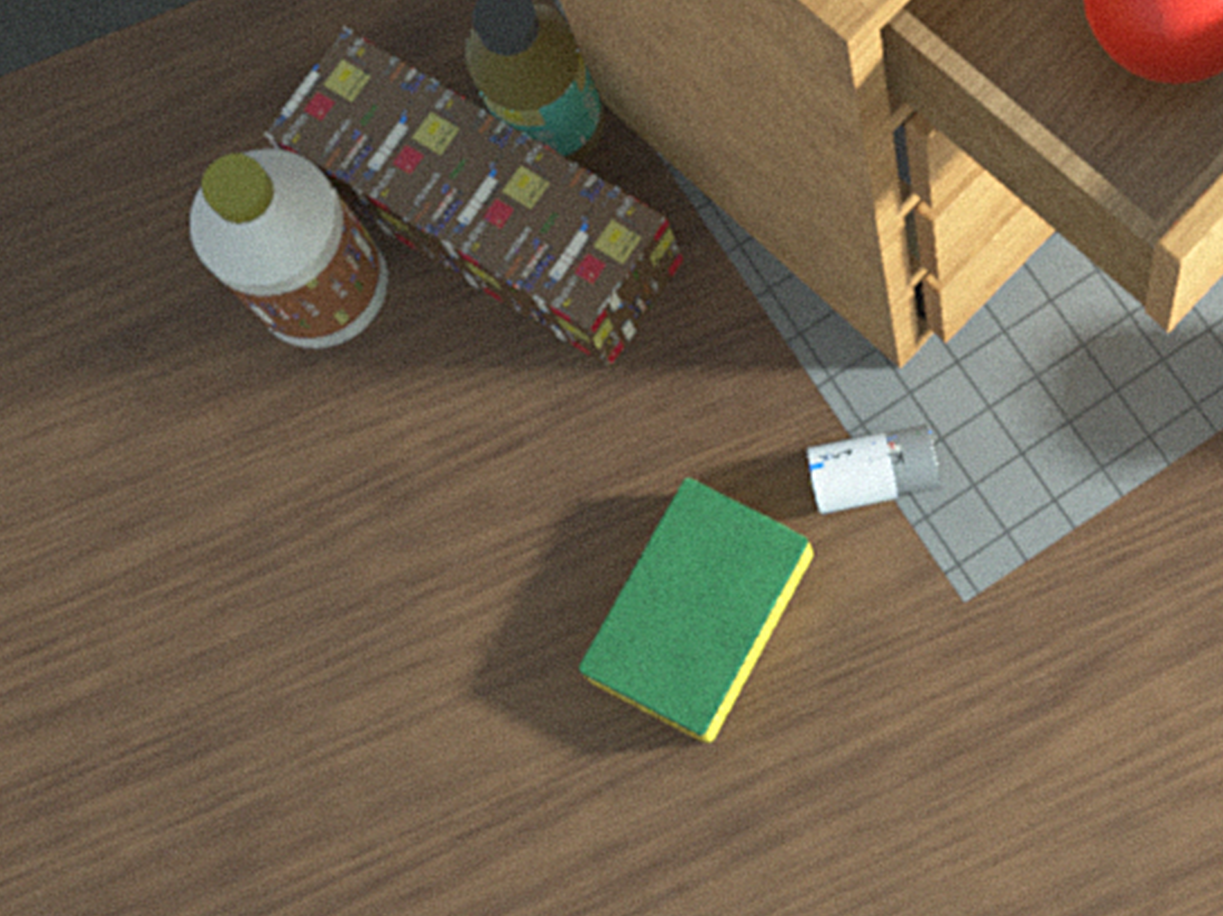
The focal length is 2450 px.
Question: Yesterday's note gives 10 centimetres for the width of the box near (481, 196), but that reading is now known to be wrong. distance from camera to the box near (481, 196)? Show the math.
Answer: Actual size ≈ 7.6 cm
Edges: (436, 259), (515, 129)
Apparent size = sqrt((515 - 436)^2 + (259 - 129)^2) = 152 px
Distance from the camera = focal length * actual size / apparent size = 2450 * 7.6 / 152 = 122.5 cm
